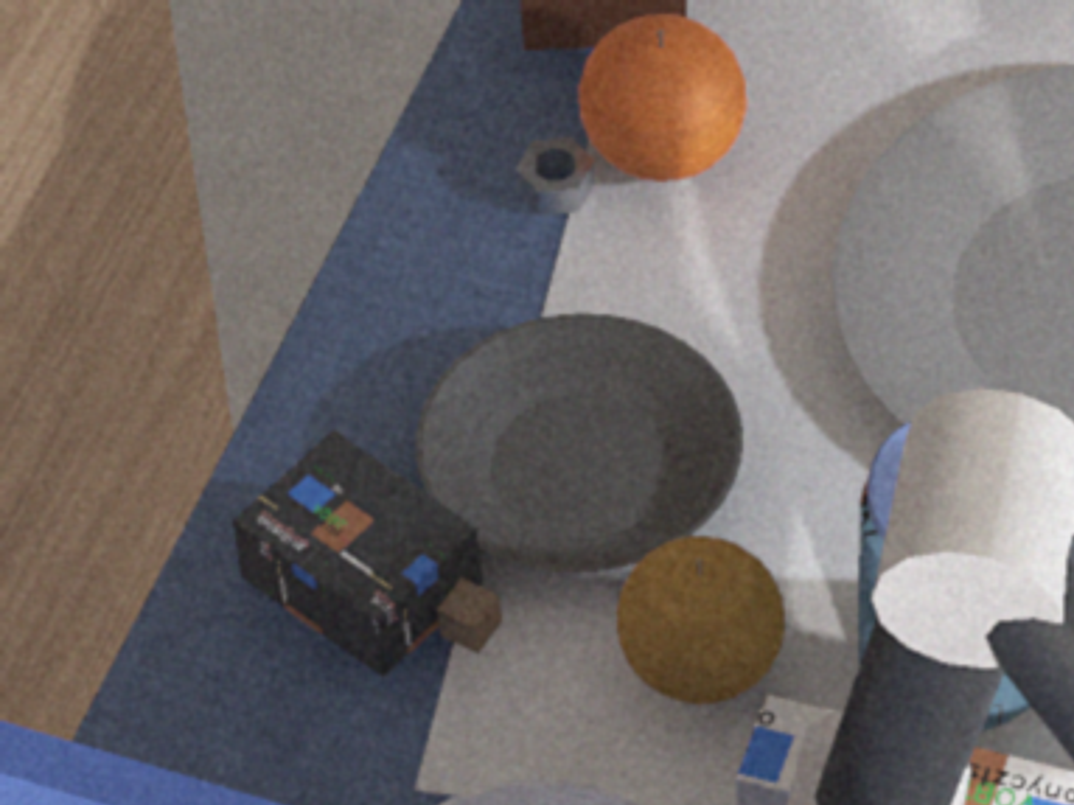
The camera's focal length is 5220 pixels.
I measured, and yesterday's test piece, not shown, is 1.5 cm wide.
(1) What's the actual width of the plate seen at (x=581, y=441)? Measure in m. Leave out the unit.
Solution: 0.15
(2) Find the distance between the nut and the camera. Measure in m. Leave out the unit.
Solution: 2.44
